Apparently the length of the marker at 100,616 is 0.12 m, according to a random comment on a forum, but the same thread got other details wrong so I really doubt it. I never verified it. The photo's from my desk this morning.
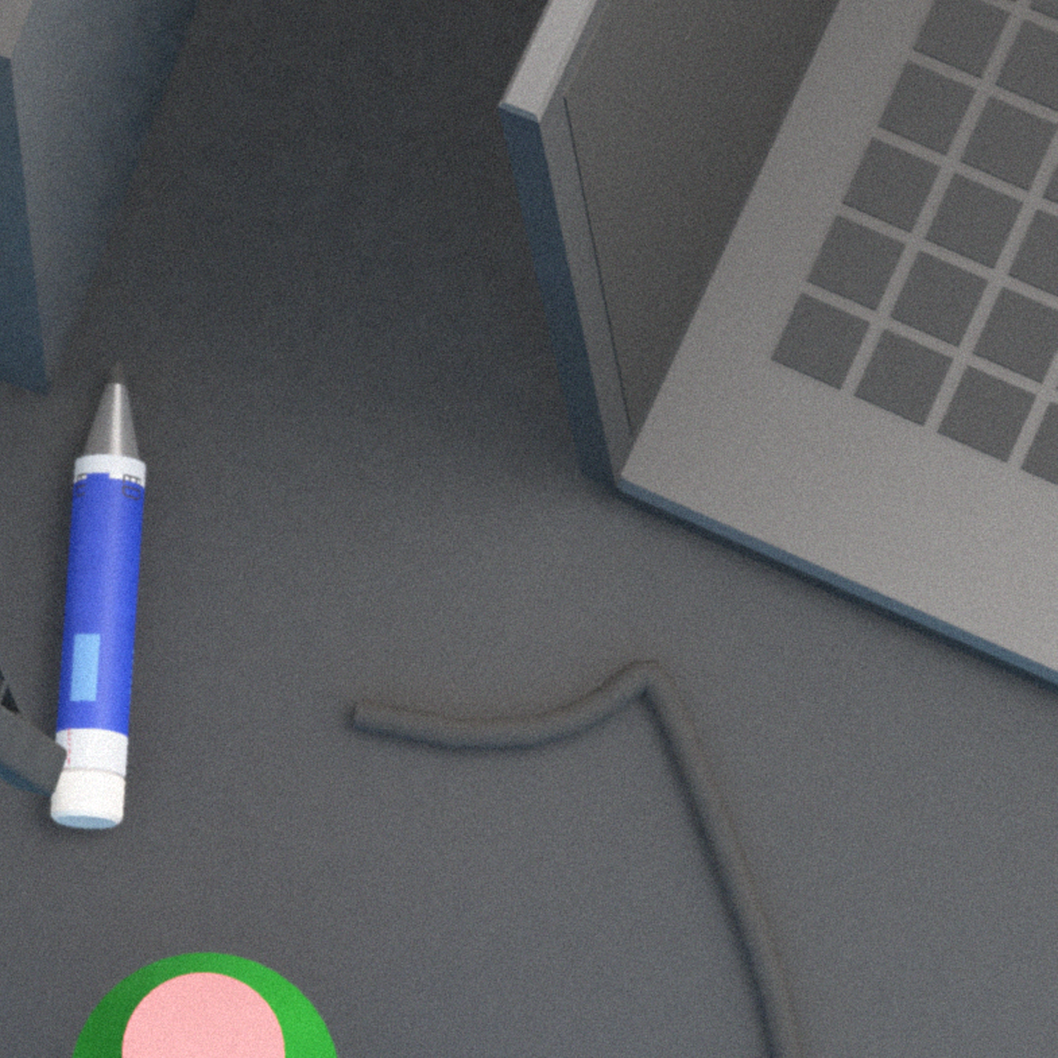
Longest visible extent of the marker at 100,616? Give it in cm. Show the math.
Depth ≈ 126.7 cm
Edges: (85, 826), (118, 360)
Apparent span = √((118 - 85)² + (826 - 360)²) = 467 px
Focal length ≈ 6080 px
True span = depth · apparent span / focal length = 126.7 · 467 / 6080 = 9.7 cm
